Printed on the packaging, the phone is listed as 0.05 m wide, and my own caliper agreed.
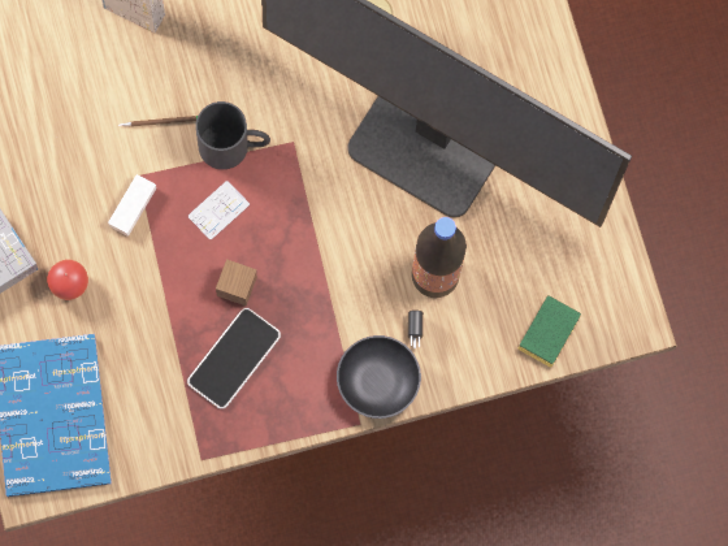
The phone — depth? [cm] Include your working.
Physical size = 5.0 cm, as given
Edge pixels: (216, 344), (252, 372)
Size in the image = sqrt((252 - 216)^2 + (372 - 344)^2) = 46 px
Focal length: about 2750 px
Distance from the camera = focal length * physical size / size in the image = 2750 * 5.0 / 46 = 298.9 cm
